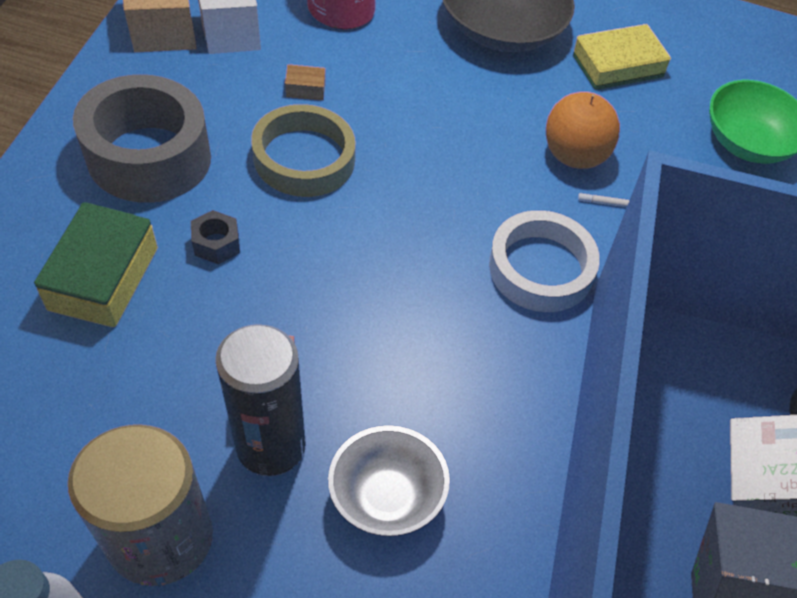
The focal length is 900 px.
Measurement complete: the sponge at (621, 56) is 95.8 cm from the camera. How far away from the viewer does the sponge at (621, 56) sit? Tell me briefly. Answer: It's 95.8 cm away.
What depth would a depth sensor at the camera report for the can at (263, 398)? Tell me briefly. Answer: Depth: 59 cm.
